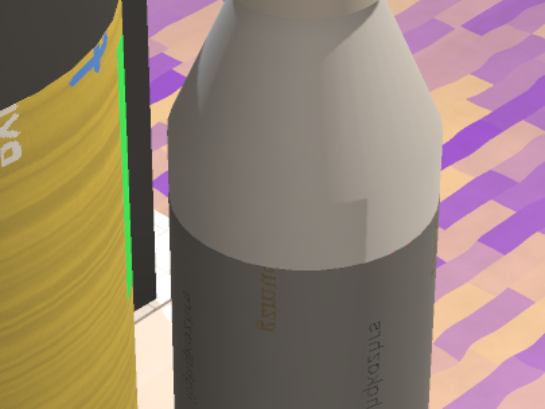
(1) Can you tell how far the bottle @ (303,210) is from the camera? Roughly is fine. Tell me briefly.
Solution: 0.4 m or so.
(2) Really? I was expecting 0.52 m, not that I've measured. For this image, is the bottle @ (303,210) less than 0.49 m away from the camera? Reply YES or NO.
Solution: YES.
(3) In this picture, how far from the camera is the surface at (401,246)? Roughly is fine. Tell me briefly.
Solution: 0.42 m, roughly.
